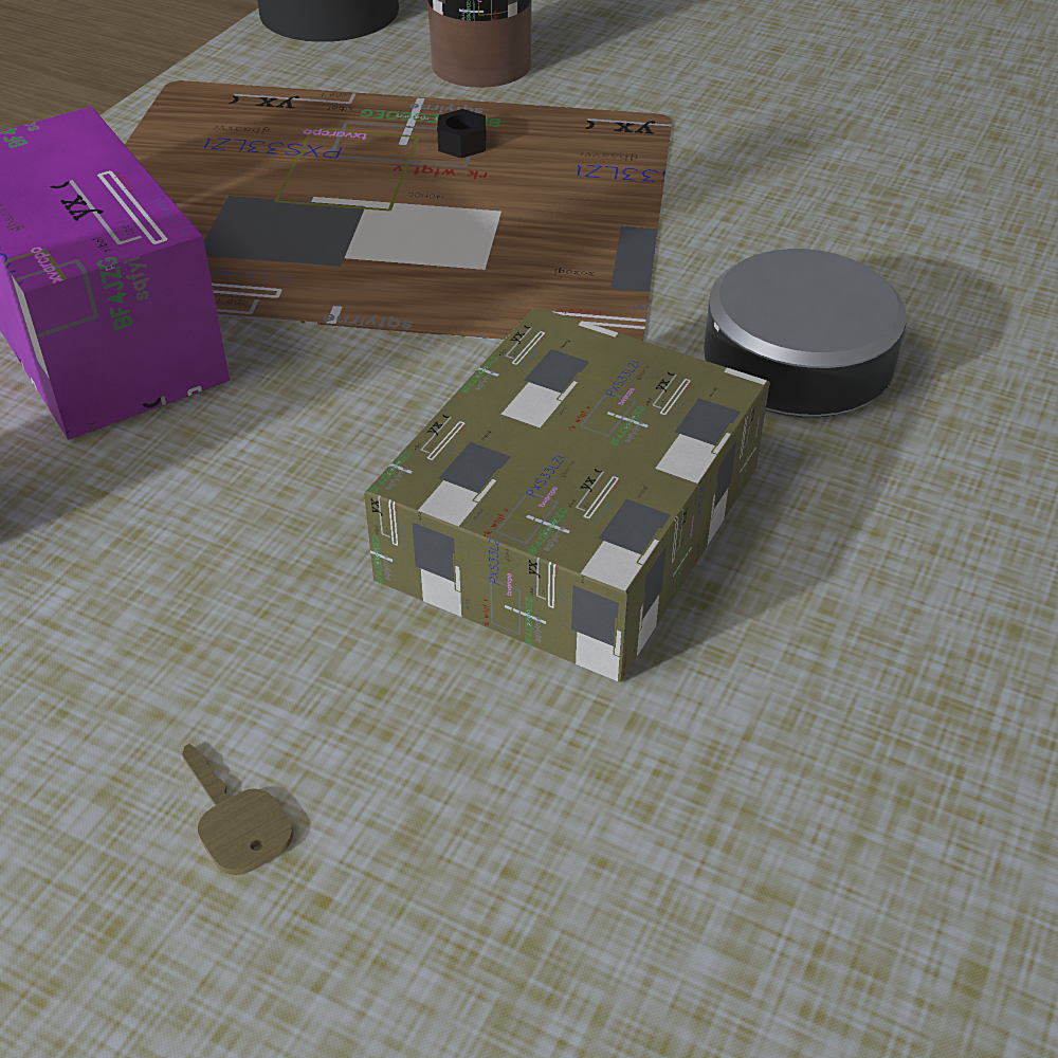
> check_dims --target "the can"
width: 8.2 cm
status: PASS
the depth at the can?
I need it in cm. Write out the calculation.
True size ~ 8.2 cm (as stated)
Edges: (707, 320), (900, 345)
Size in pixels = sqrt((900 - 707)**2 + (345 - 320)**2) = 195 px
Focal length ~ 1400 px
Distance = focal length * true size / size in pixels = 1400 * 8.2 / 195 = 58.9 cm
